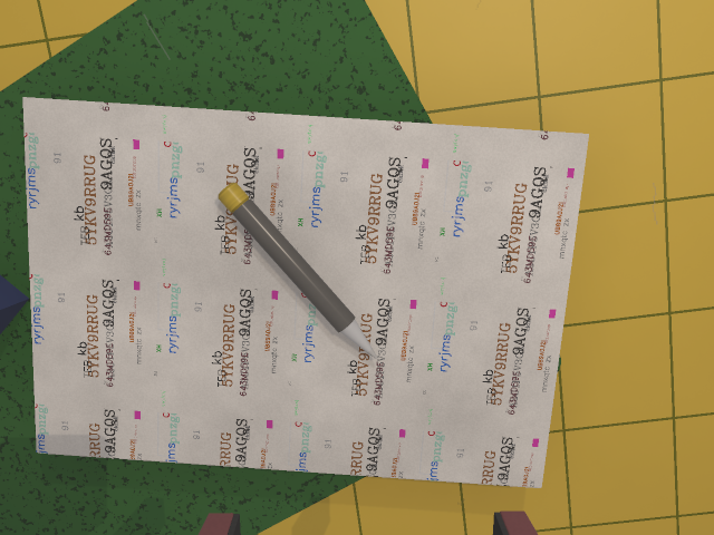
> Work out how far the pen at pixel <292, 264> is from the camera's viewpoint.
0.237 metres
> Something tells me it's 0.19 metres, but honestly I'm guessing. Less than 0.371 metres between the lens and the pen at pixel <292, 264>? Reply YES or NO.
YES
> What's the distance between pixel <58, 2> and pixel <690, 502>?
0.391 metres
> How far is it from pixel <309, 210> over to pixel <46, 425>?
0.159 metres
